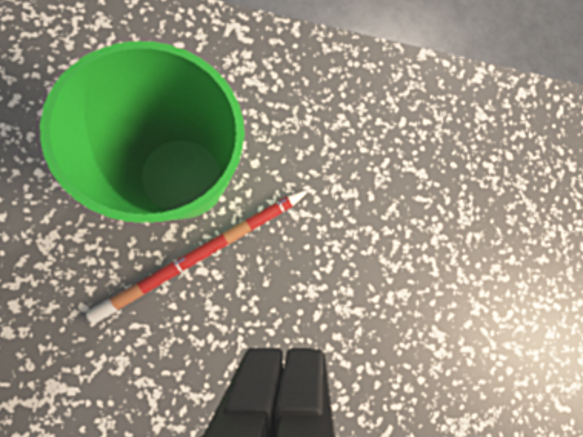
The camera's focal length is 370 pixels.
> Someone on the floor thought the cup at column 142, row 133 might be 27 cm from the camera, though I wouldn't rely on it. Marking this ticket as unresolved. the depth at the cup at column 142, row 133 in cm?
20 cm
